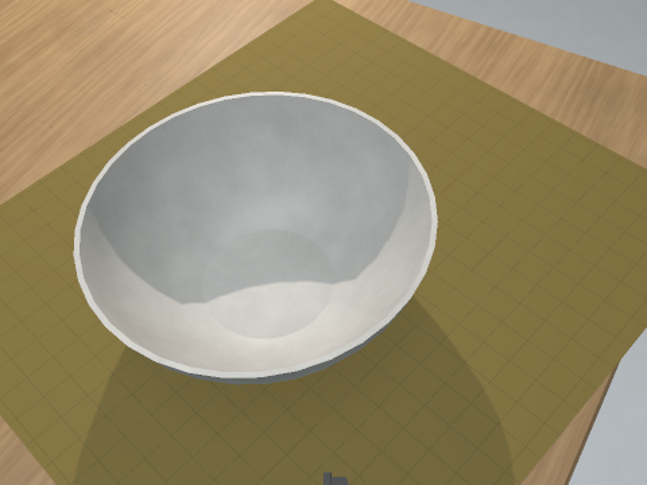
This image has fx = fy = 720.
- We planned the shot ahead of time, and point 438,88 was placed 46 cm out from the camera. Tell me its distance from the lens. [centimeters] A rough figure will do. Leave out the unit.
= 46
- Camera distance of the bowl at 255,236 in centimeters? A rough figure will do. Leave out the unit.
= 39
